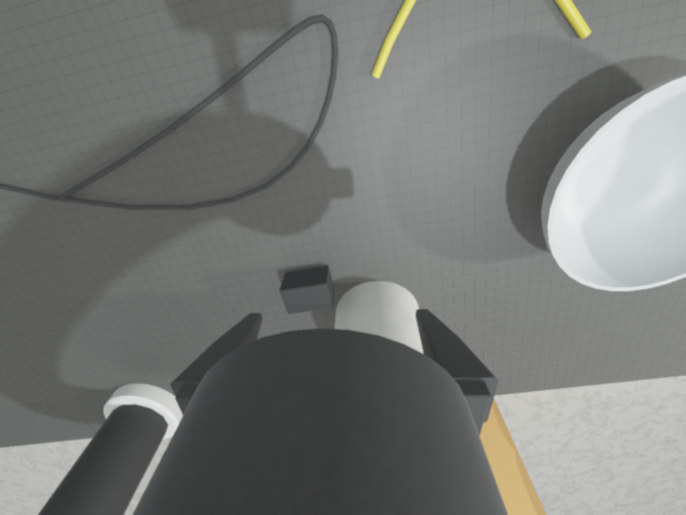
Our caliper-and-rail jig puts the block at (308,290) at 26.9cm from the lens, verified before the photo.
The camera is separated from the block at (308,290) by 26.9cm.
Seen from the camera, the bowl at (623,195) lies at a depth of 24.9cm.
